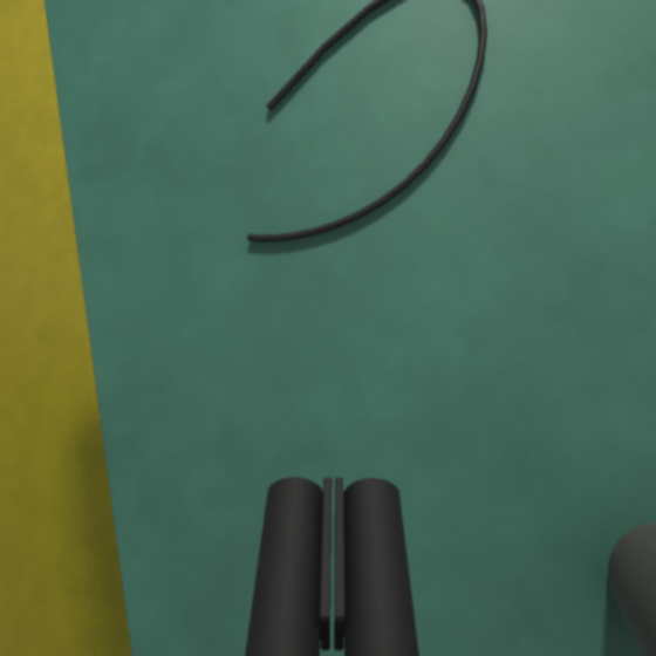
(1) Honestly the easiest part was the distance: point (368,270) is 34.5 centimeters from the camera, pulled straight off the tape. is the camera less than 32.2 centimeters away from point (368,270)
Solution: no
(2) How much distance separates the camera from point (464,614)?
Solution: 30.1 centimeters
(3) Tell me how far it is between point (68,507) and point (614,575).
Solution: 138.2 centimeters
